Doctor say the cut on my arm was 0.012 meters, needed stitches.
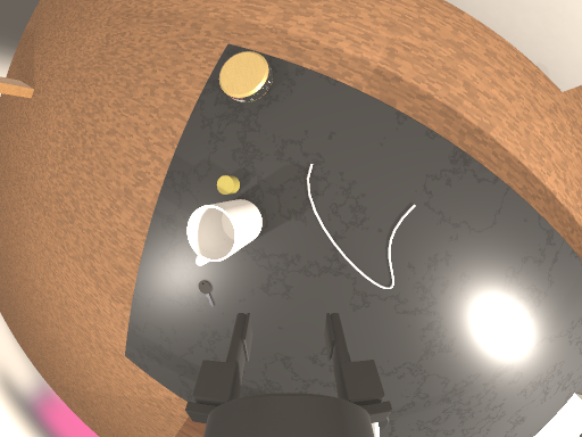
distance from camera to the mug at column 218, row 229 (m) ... 0.409
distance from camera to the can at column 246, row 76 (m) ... 0.352
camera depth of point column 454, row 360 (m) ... 0.387
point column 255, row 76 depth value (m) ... 0.35
